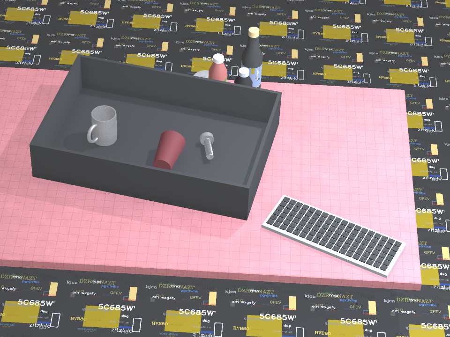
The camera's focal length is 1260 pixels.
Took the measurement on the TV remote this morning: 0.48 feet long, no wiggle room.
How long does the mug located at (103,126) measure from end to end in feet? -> 0.4 feet
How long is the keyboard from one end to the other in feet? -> 1.2 feet
